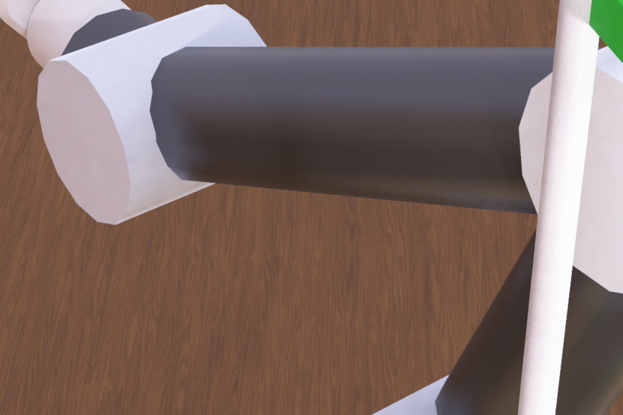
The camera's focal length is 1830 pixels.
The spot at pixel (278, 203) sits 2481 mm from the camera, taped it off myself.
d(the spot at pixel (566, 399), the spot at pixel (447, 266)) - 1554 mm
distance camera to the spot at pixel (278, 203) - 2481 mm
